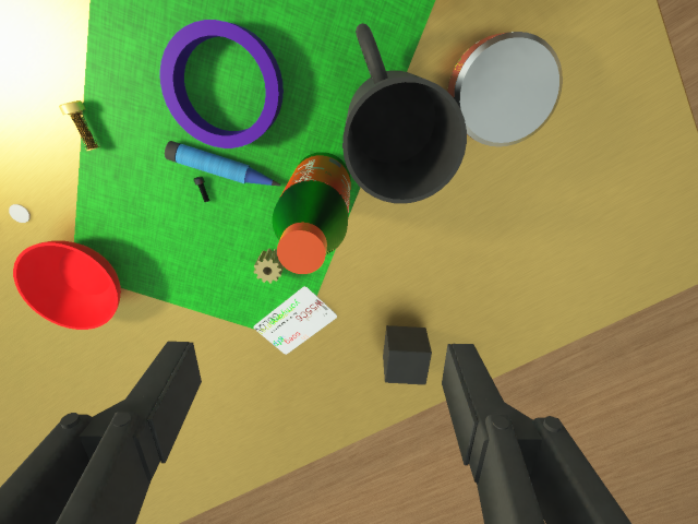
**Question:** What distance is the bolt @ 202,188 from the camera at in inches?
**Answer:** 15.4 in

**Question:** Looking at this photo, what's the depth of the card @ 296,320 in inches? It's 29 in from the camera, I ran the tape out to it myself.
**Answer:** 29 in

